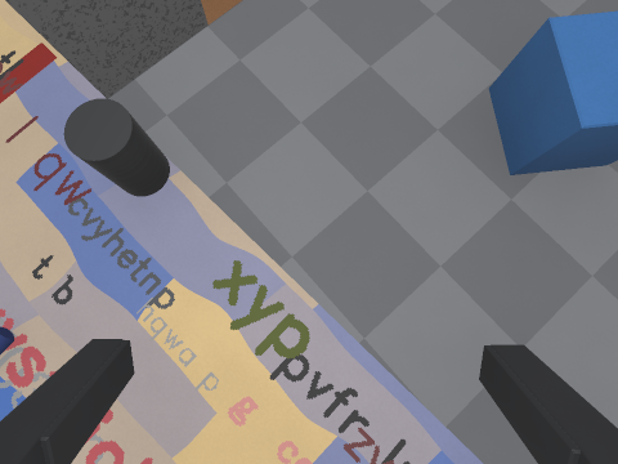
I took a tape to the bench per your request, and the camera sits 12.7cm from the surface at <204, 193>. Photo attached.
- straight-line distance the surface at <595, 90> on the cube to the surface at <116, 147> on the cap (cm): 12.9
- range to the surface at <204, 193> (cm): 12.7
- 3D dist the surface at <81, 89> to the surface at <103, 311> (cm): 8.3
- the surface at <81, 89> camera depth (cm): 13.4
